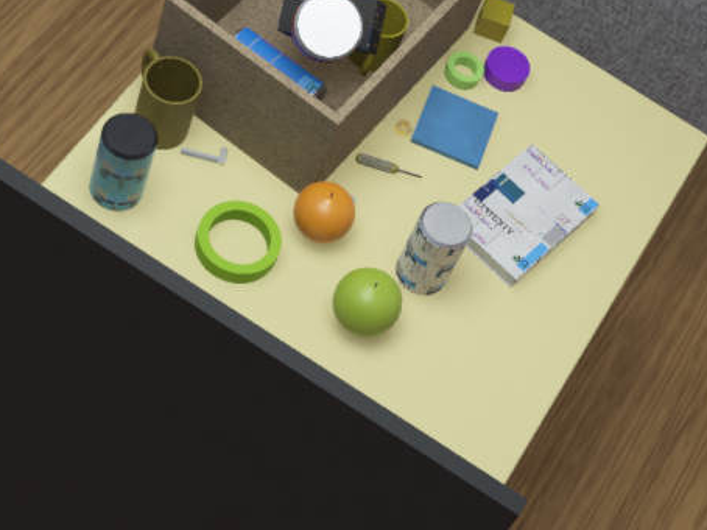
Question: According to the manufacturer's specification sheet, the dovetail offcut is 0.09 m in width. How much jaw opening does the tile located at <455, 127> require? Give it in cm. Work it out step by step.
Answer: Distance from the camera ≈ 253.4 cm
Edge pixels: (422, 113), (488, 141)
Span in the image = √((488 − 422)² + (141 − 113)²) = 72 px
Focal length ≈ 1940 px
Real span = distance from the camera × span in the image / focal length = 253.4 × 72 / 1940 = 9.4 cm
